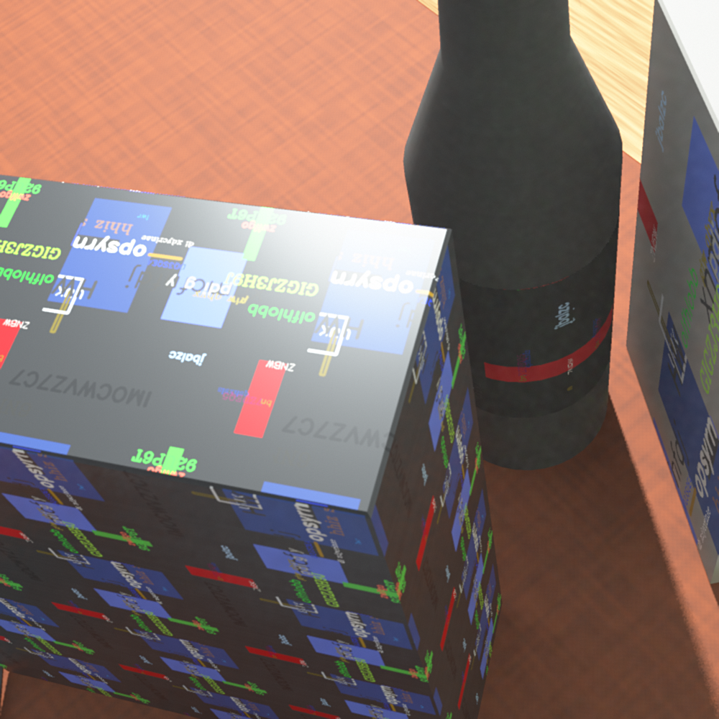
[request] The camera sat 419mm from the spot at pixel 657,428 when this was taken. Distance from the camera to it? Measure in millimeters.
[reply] 419mm
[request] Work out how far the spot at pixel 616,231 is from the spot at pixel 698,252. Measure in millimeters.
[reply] 29mm
